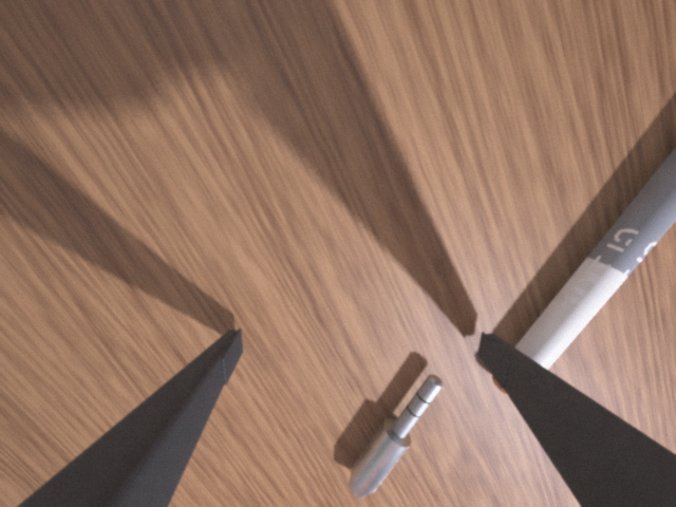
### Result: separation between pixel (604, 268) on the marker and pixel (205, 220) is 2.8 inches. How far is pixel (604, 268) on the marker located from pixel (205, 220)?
2.8 inches.

